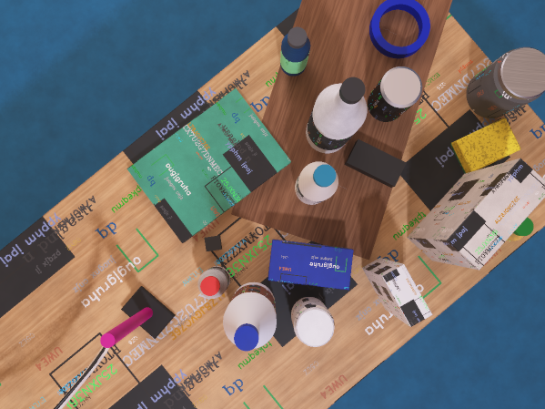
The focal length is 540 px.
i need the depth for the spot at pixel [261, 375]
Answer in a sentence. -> I'd say 95.1 cm.
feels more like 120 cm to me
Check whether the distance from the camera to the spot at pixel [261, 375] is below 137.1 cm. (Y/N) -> Y
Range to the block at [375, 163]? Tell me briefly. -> 93.8 cm or so.
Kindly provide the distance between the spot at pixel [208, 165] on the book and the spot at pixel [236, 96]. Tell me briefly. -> ~13.1 cm
